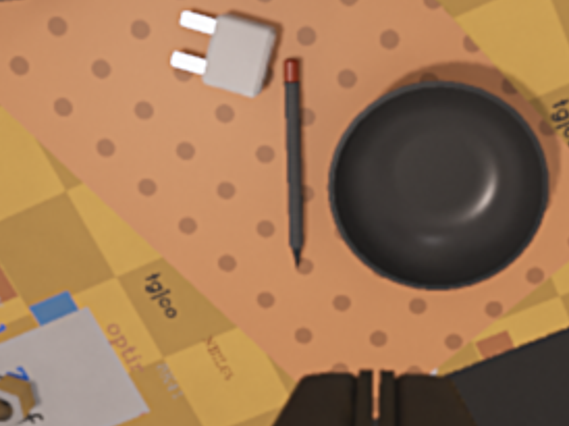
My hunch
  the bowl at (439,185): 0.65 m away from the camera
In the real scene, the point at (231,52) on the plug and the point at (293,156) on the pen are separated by 0.065 m, point to point.
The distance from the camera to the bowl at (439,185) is 0.368 m.
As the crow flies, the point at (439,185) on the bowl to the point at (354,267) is 0.07 m.
